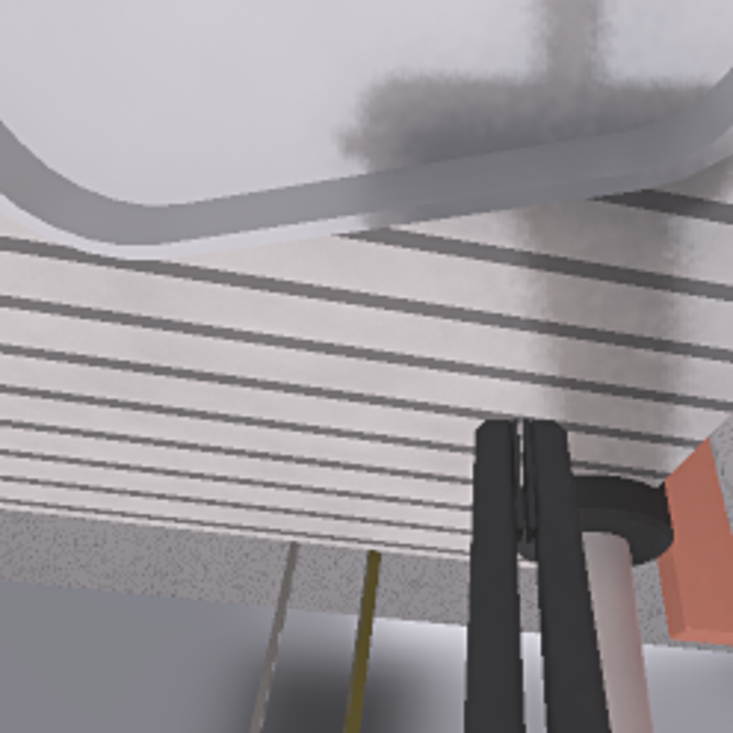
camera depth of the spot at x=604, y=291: 22.3 cm
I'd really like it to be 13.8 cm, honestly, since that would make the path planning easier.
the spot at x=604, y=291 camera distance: 22.3 cm
